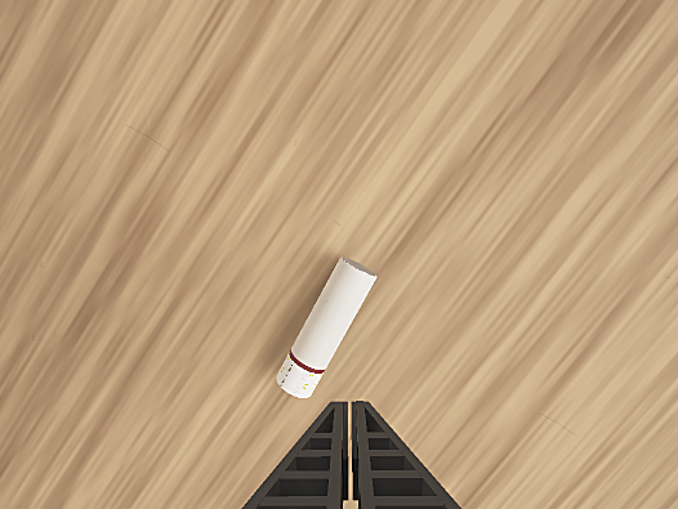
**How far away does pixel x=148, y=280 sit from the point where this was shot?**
Estimated at 157mm.

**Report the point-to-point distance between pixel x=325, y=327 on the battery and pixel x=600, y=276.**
They're about 99mm apart.

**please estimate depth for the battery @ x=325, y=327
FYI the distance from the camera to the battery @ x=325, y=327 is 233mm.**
233mm.

